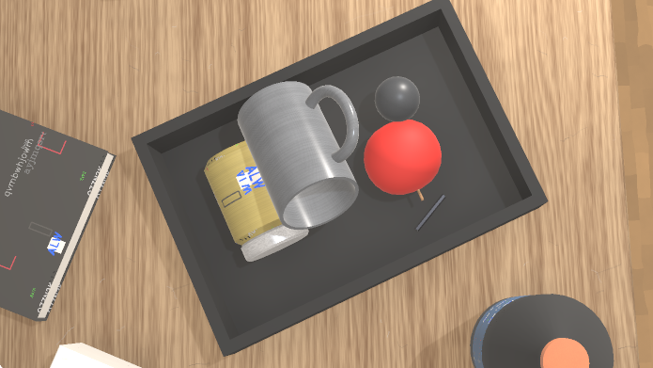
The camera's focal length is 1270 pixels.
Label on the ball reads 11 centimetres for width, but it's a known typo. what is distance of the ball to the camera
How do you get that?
True span ≈ 3.8 cm
Opposite edges: (381, 115), (412, 83)
Apparent span = √((412 - 381)² + (115 - 83)²) = 45 px
Depth = focal length × true span / apparent span = 1270 × 3.8 / 45 = 107.2 cm
